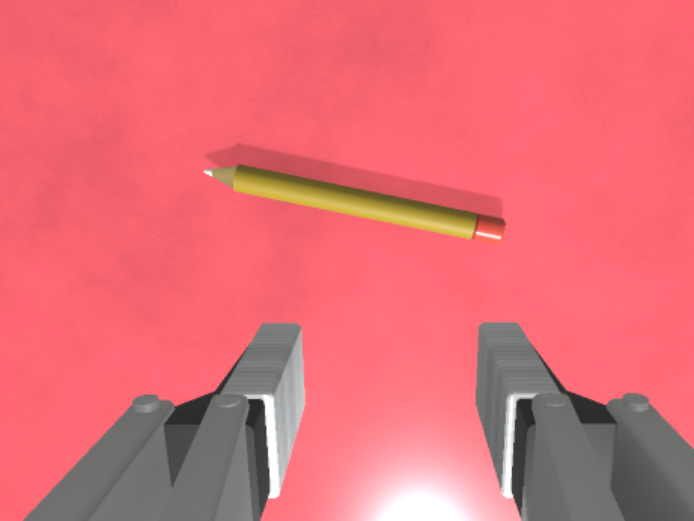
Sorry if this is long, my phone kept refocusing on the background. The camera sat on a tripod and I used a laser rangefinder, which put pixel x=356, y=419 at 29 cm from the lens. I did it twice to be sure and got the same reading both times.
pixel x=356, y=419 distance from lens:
29 cm
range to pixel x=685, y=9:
24 cm
